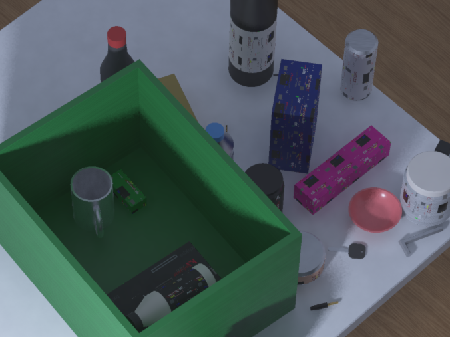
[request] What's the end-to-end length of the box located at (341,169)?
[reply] 0.18 m
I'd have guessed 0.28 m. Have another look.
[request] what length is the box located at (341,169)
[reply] 0.18 m
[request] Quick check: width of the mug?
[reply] 0.06 m
